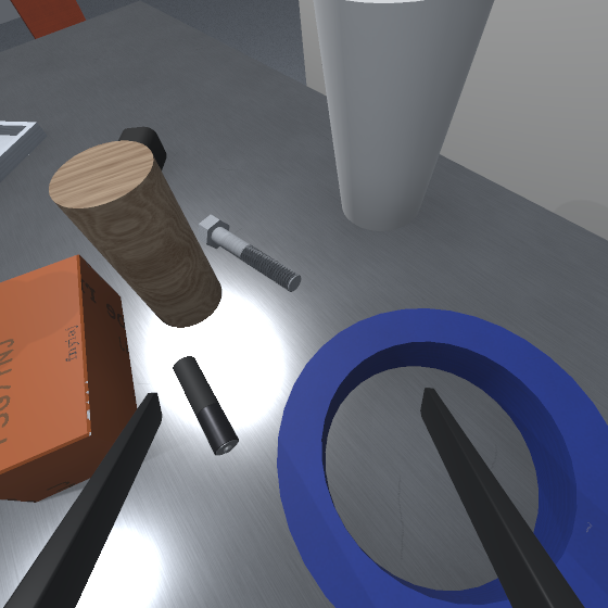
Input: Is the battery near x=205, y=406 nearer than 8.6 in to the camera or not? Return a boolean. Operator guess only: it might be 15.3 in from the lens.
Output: True
